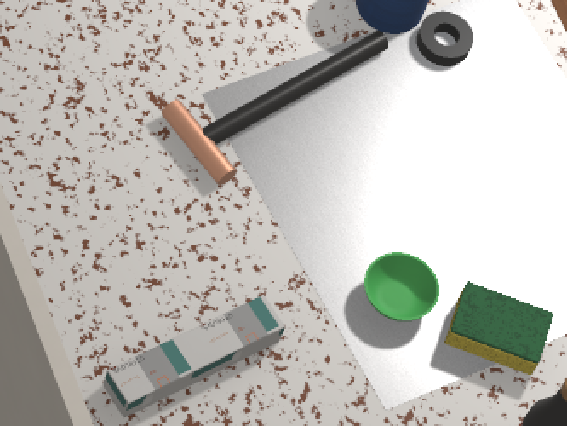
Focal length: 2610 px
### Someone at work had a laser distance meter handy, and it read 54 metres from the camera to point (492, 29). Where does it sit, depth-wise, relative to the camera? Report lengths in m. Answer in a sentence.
Roughly 3.17 metres. The 54 metres figure must have the wrong number or unit.

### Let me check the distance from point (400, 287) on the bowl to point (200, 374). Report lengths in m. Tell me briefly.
~0.27 metres

